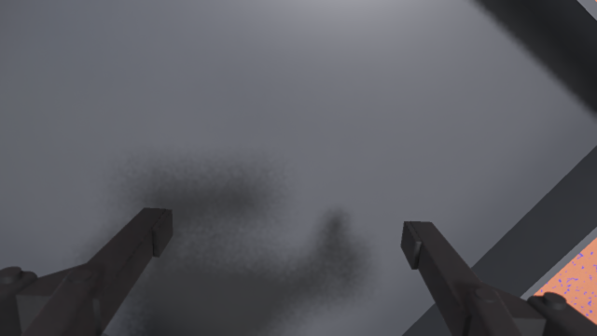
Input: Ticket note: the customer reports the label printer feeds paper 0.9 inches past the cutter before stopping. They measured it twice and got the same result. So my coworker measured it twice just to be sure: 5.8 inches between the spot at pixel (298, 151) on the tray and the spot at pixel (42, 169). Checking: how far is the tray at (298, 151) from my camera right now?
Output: 9.8 inches
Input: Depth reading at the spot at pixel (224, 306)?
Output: 11.1 inches
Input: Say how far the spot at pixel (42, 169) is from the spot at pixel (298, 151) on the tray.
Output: 5.8 inches
